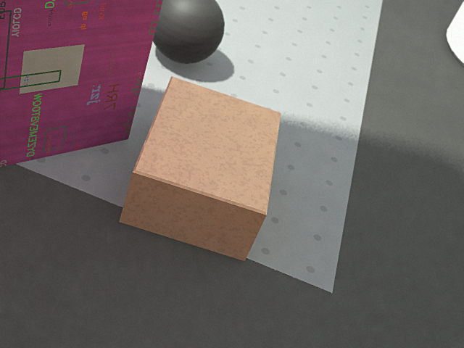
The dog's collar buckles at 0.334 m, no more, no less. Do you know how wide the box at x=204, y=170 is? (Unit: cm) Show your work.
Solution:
Depth ≈ 25.3 cm
Edges: (142, 147), (270, 190)
Size in the image = √((270 - 142)² + (190 - 147)²) = 135 px
Focal length ≈ 660 px
True size = depth × size in the image / focal length = 25.3 × 135 / 660 = 5.2 cm
